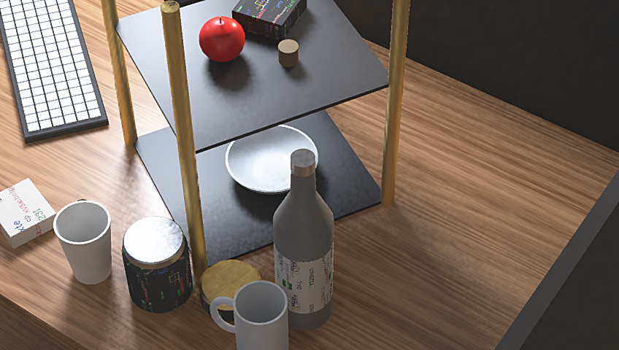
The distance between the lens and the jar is 153 centimetres.
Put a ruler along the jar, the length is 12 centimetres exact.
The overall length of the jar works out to 12 centimetres.
